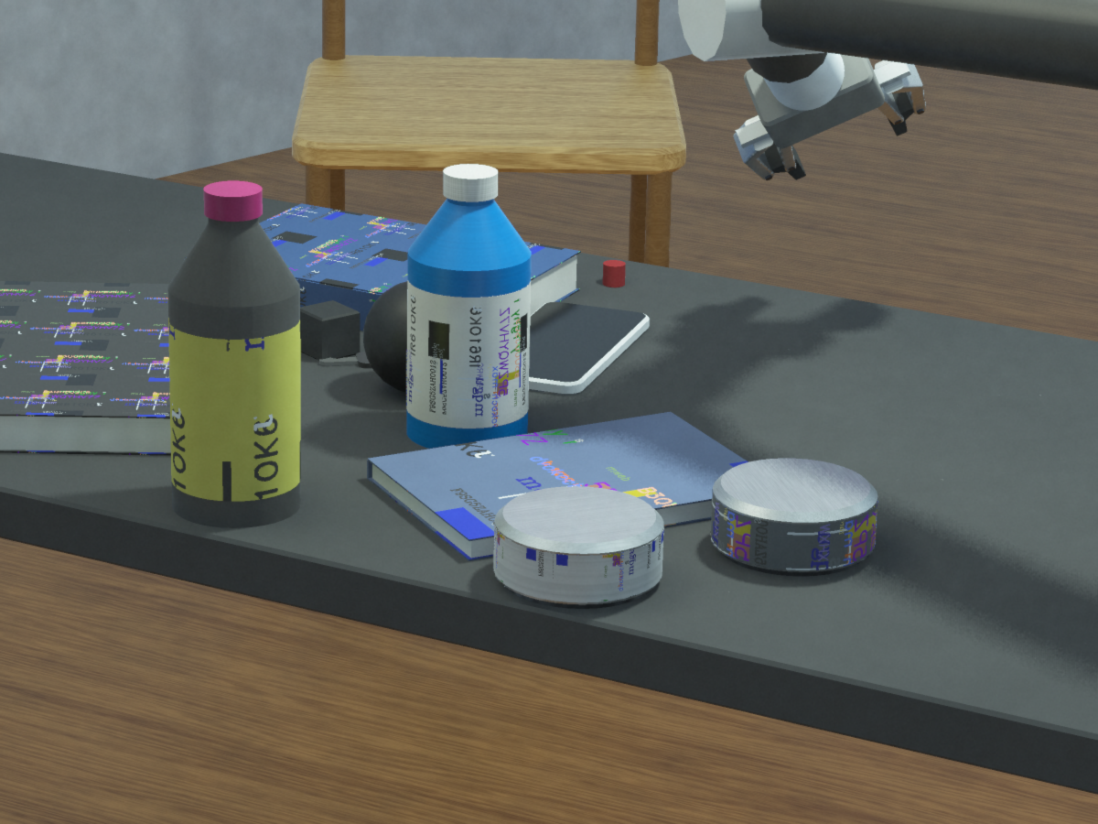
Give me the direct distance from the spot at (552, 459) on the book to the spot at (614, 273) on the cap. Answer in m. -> 0.35 m.
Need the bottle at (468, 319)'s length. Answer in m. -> 0.15 m.
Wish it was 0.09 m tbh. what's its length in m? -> 0.15 m.
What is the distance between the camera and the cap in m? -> 2.1 m.
